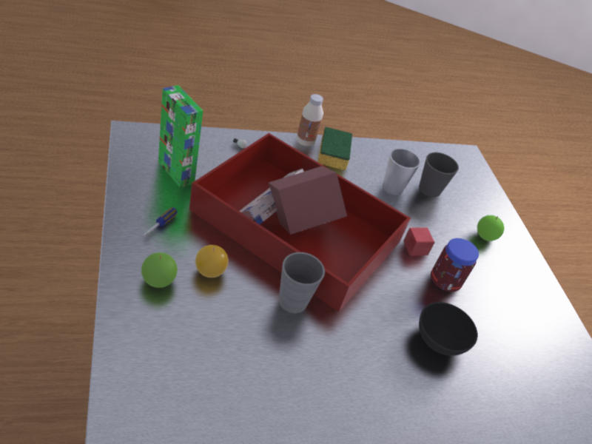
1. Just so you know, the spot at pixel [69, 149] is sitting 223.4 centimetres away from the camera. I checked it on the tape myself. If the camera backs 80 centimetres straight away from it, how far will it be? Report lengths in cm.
303.4
